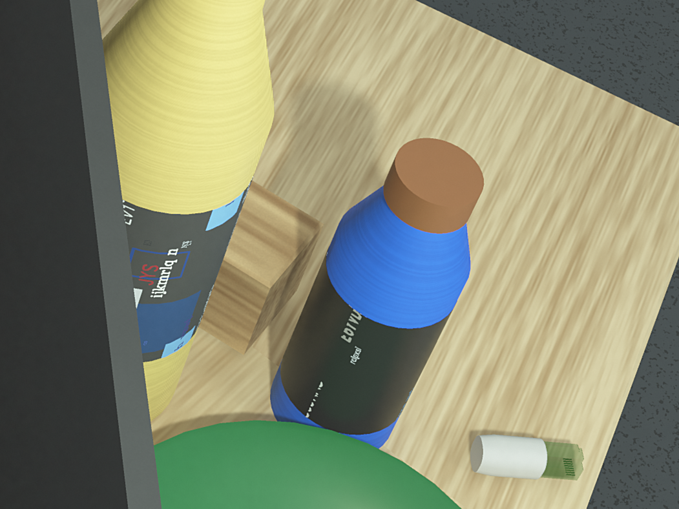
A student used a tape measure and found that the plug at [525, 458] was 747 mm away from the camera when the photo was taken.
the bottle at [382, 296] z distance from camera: 676 mm
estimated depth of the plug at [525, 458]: 747 mm
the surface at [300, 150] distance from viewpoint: 839 mm
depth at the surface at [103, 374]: 464 mm
